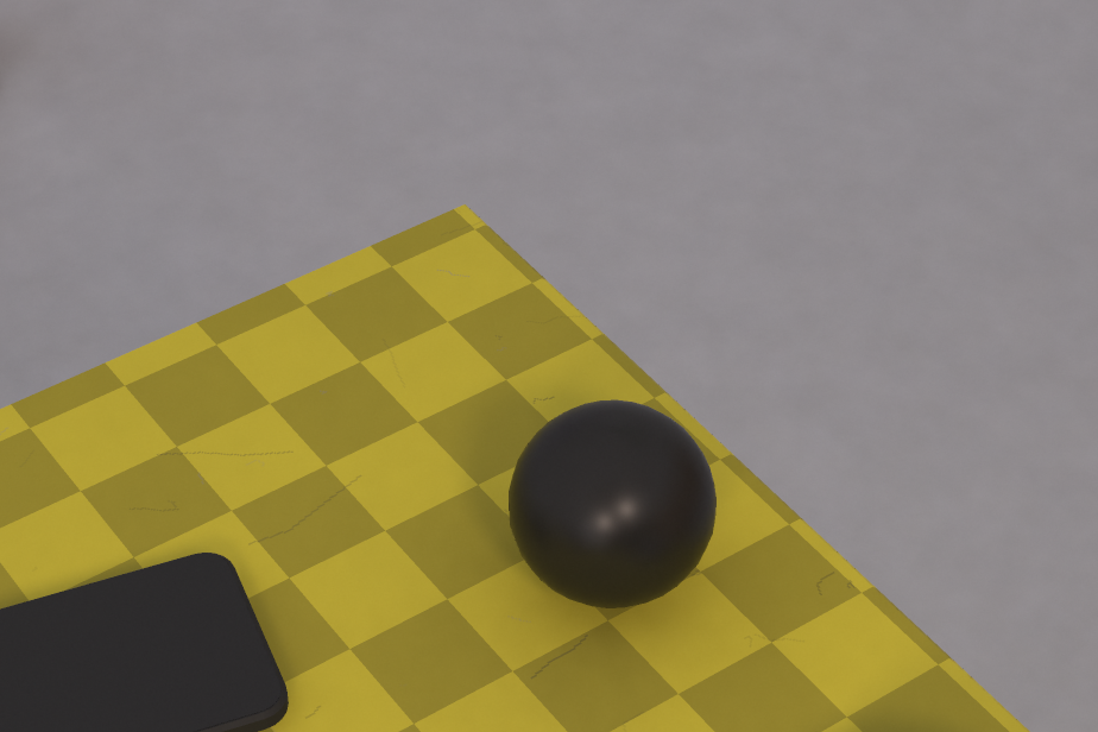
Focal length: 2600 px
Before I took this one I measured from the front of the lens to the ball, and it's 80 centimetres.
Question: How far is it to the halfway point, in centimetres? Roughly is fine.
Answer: 40

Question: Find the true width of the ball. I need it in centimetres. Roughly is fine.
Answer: 7

